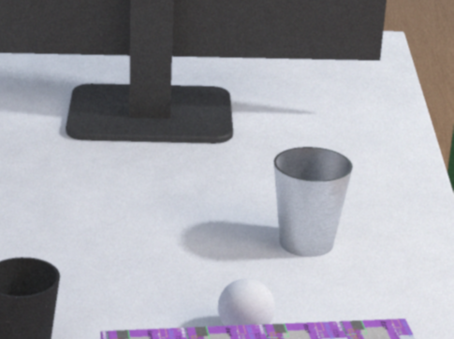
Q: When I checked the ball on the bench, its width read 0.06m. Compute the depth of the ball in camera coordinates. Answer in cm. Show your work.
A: True size = 6.0 cm (from the question)
Endpoints: (218, 302), (273, 300)
Size in the image = sqrt((273 - 218)^2 + (302 - 300)^2) = 55 px
Focal length: about 1330 px
Depth = focal length * true size / size in the image = 1330 * 6.0 / 55 = 145.1 cm
